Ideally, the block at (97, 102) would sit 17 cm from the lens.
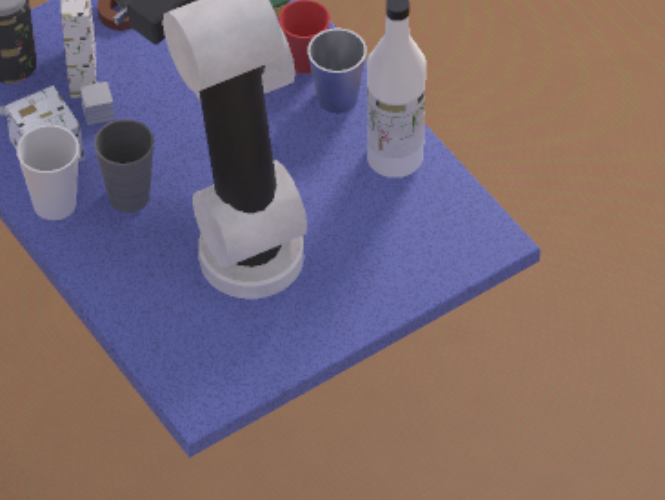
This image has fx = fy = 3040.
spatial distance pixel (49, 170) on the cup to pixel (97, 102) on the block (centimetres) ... 13
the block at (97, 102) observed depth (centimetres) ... 408
